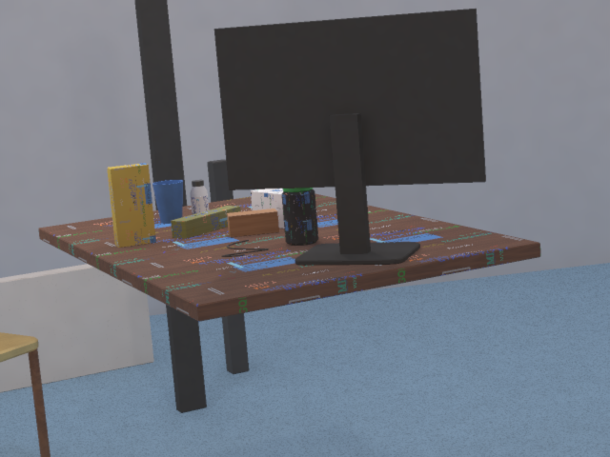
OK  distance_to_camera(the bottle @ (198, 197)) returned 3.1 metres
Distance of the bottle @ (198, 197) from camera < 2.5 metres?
no
